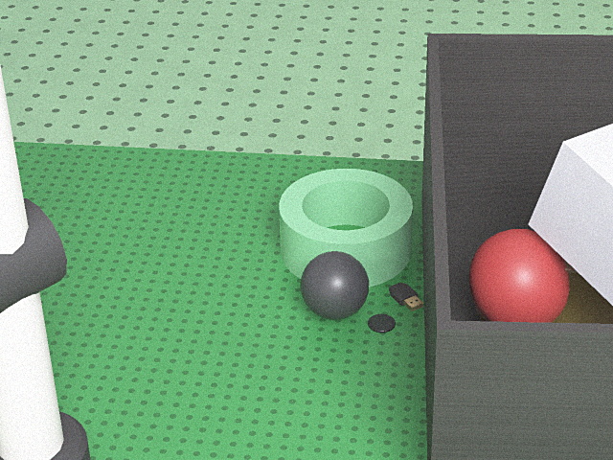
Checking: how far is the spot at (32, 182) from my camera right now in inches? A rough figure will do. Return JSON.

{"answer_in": 53}

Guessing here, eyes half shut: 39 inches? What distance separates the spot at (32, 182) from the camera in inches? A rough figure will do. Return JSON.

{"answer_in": 53}

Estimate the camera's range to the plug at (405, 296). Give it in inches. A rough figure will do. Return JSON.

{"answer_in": 46}

